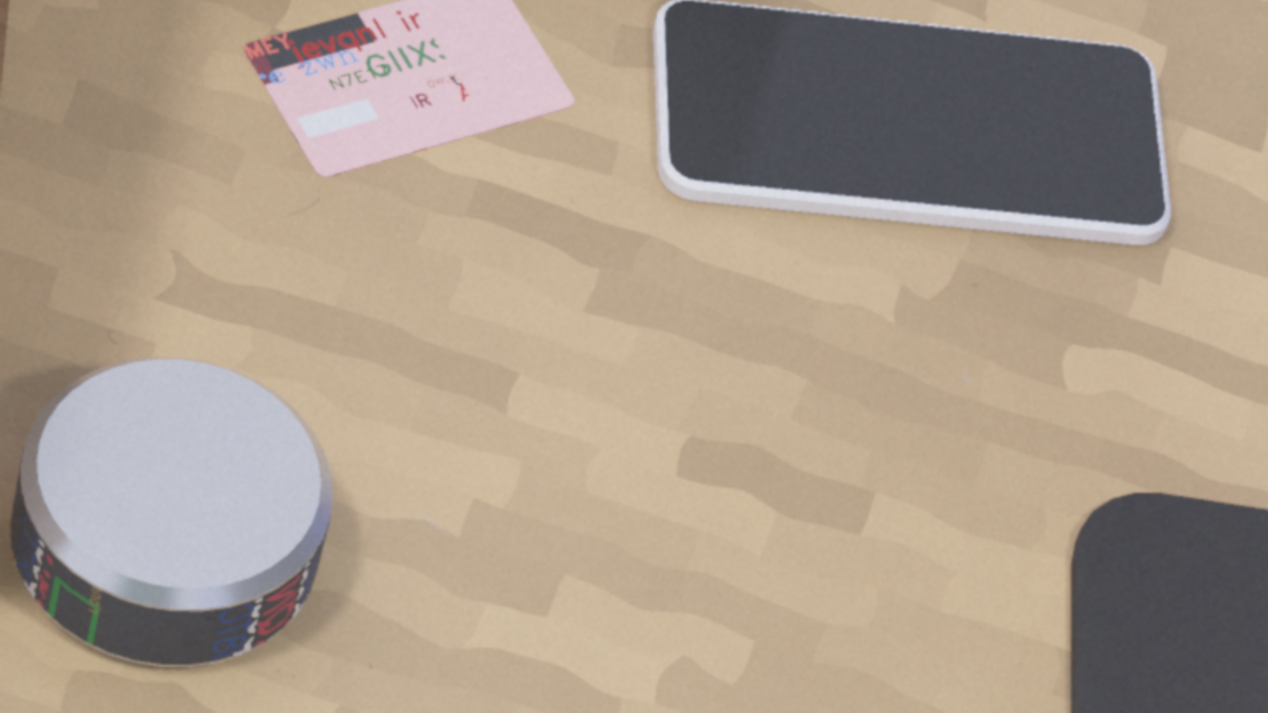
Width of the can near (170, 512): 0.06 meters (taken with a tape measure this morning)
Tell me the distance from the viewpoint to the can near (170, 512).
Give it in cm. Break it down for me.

True size = 6.0 cm, as given
Edge pixels: (16, 484), (323, 539)
Apparent size = √((323 - 16)² + (539 - 484)²) = 312 px
Focal length ≈ 5900 px
Distance from the camera = focal length · true size / apparent size = 5900 · 6.0 / 312 = 113.5 cm
